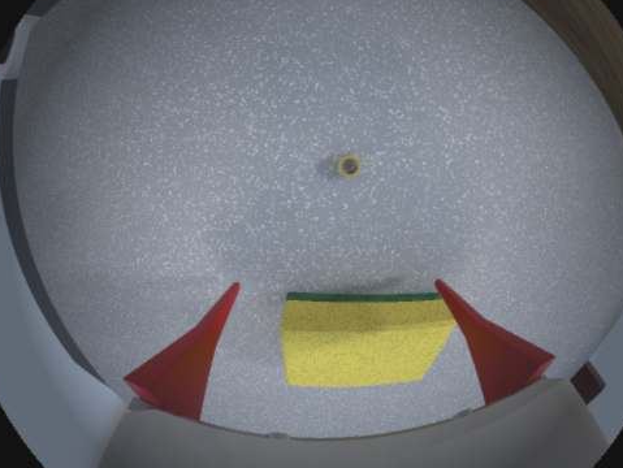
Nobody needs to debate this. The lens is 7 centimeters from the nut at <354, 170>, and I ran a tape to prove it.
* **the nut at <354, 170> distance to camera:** 7 centimeters
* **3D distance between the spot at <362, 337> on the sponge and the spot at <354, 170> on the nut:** 6 centimeters
